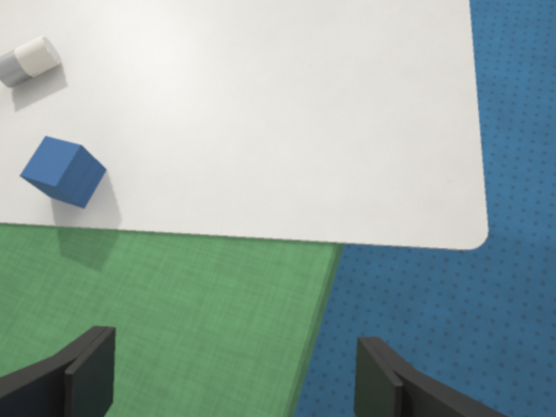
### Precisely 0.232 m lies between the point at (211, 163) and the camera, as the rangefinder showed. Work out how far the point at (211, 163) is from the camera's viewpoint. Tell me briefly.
Using the given value, 0.232 m.

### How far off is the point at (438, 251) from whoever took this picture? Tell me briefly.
0.693 m.

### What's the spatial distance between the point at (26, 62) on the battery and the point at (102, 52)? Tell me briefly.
It comes to 0.049 m.

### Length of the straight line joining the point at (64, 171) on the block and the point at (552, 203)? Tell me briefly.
0.716 m

